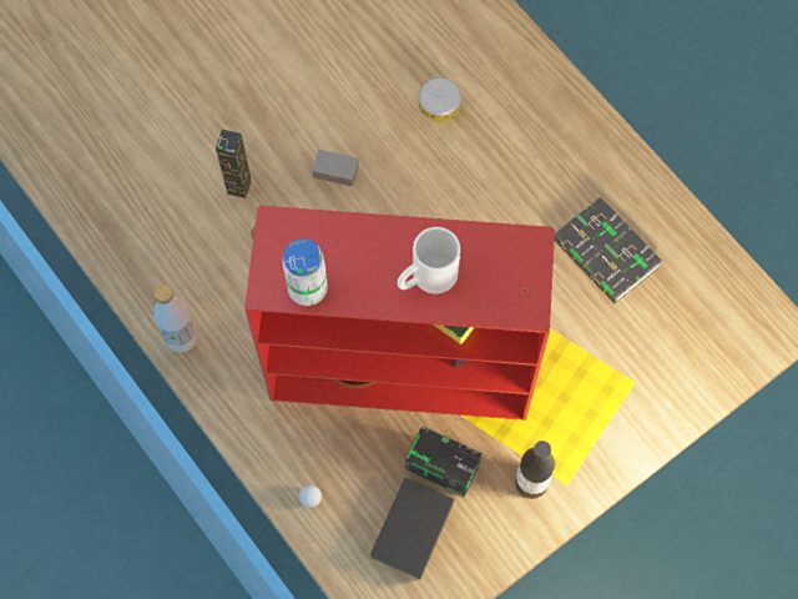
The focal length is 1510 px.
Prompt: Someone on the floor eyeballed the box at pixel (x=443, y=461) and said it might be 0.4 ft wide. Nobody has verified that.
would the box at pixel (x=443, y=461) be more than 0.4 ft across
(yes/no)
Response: no

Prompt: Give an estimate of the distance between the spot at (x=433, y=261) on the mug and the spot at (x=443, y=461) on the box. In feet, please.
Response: It comes to 1.5 ft.

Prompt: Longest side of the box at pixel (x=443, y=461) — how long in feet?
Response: Looks like 0.4 ft.

